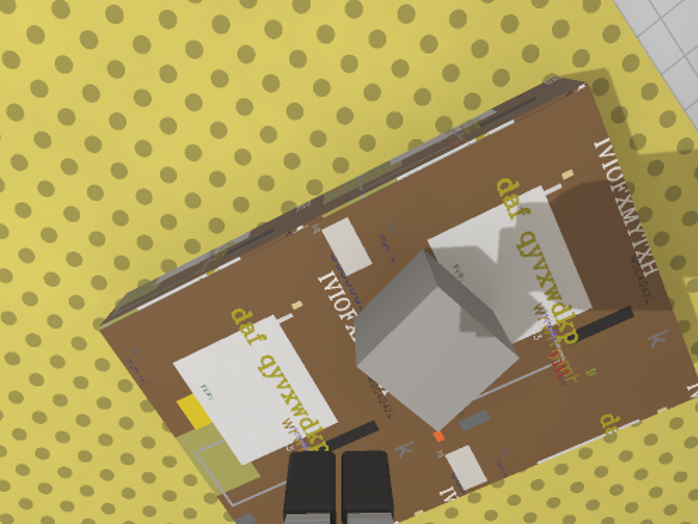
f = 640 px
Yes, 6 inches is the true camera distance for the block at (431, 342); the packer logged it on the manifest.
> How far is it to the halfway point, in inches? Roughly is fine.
3
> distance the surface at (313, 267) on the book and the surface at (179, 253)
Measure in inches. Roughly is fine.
2
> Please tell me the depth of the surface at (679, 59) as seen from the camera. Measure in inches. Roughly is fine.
7
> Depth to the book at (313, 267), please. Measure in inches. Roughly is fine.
7
